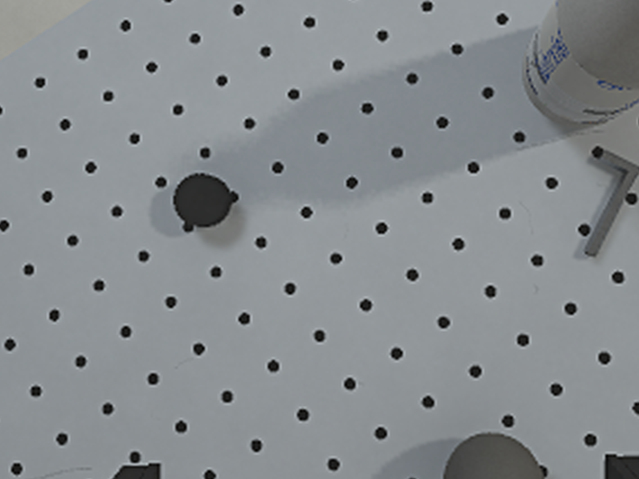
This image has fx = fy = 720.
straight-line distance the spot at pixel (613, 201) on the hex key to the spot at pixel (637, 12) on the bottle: 132mm
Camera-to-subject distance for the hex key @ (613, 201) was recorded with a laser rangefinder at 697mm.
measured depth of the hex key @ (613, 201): 697mm
